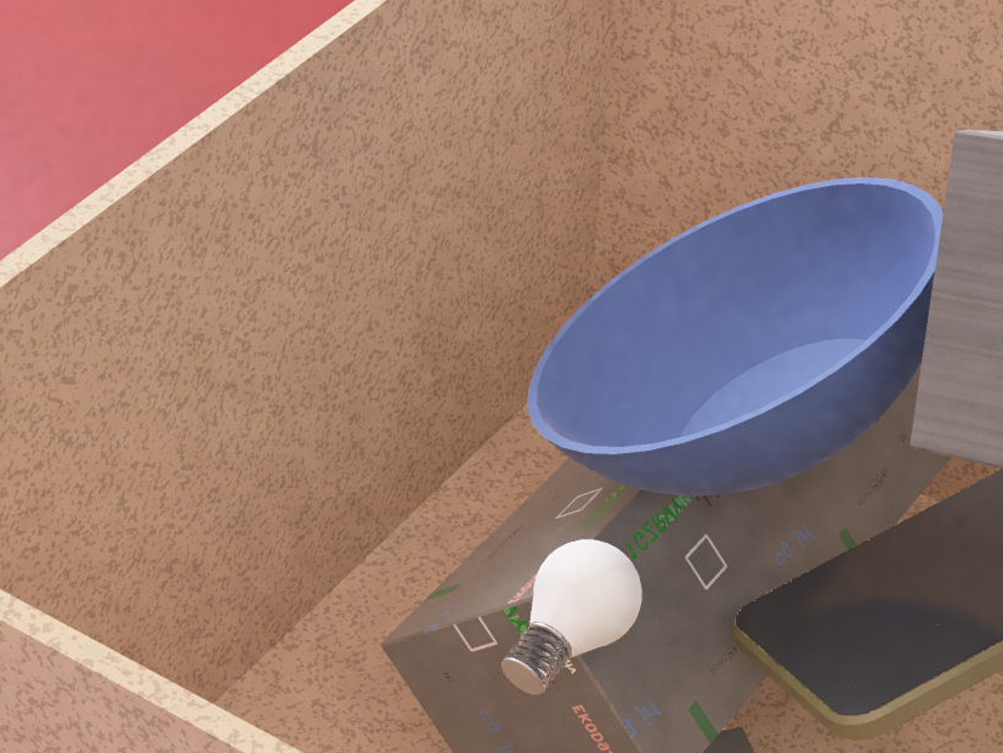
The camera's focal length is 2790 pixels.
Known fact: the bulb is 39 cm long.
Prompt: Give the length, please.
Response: That 39 cm doesn't fit this picture. I'd estimate 39 millimeters.

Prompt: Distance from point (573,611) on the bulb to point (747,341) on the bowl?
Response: approx. 132 millimeters

